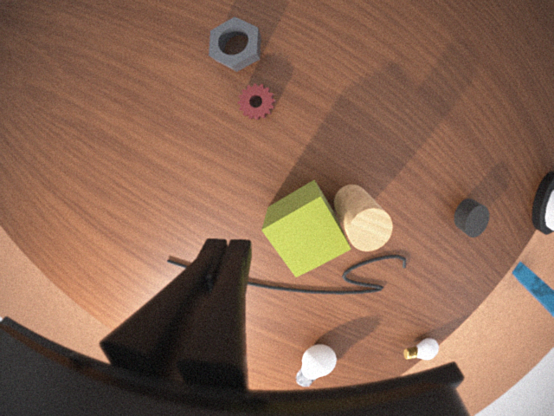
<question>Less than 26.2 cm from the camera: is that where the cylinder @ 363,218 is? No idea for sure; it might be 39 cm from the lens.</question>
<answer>Yes.</answer>
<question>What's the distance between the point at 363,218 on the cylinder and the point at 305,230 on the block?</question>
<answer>4.3 cm.</answer>
